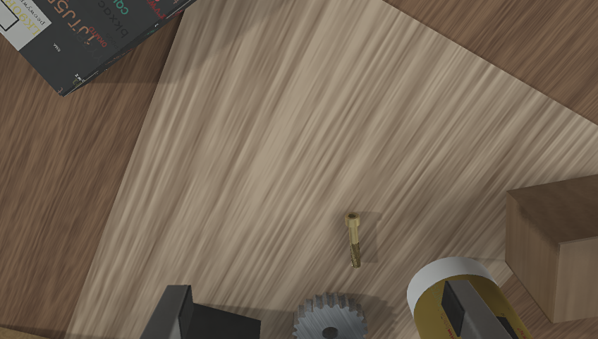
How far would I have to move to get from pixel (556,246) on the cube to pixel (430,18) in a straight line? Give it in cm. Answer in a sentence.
The vector from pixel (556,246) on the cube to pixel (430,18) has a length of 11 centimetres.
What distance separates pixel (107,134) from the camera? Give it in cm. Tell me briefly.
Along the camera's viewing axis, pixel (107,134) is 20 centimetres out.
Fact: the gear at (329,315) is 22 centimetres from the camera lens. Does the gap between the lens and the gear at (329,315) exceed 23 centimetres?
No.
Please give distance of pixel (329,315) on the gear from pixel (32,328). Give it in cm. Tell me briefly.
Straight-line distance, pixel (329,315) on the gear to pixel (32,328): 17 centimetres.
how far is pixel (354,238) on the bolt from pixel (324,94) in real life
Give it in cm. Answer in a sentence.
The segment joining pixel (354,238) on the bolt and pixel (324,94) has a length of 7 centimetres.
